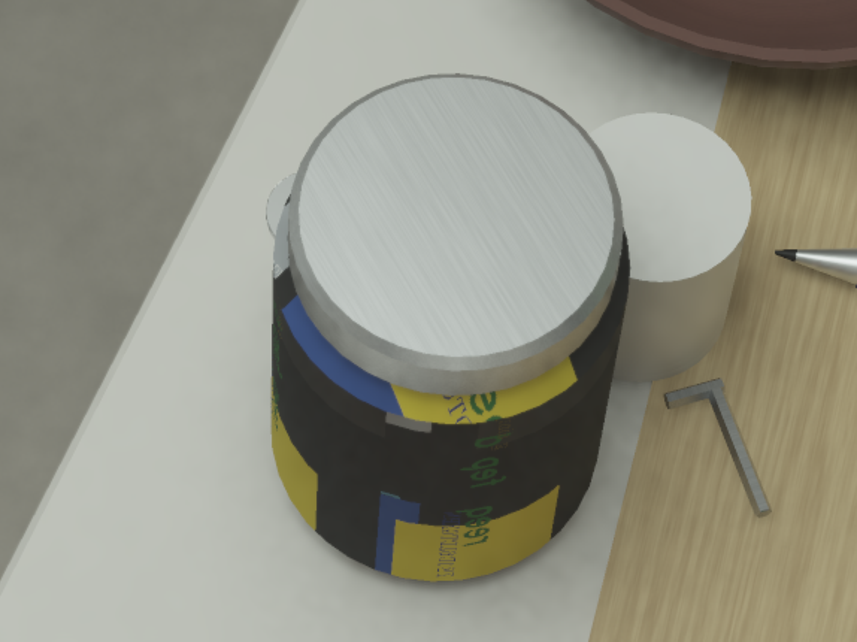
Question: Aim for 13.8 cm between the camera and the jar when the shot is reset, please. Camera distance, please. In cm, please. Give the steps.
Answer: Physical span ~ 6.9 cm
Opposite edges: (271, 321), (620, 332)
Span in pixels = sqrt((620 - 271)**2 + (332 - 321)**2) = 349 px
Focal length ~ 4090 px
Distance from the camera = focal length * physical span / span in pixels = 4090 * 6.9 / 349 = 80.9 cm
